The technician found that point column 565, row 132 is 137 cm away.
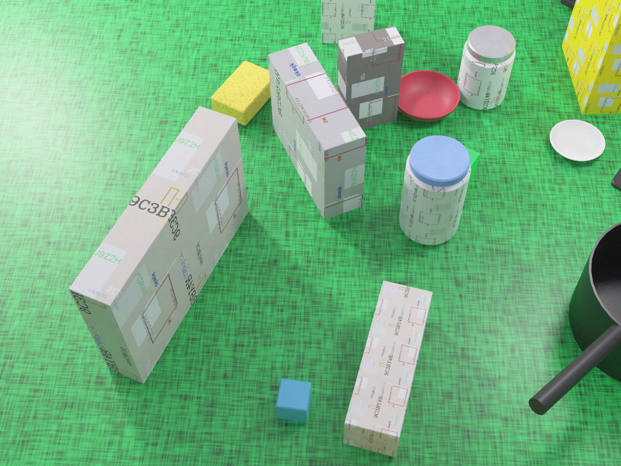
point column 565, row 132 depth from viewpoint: 137 cm.
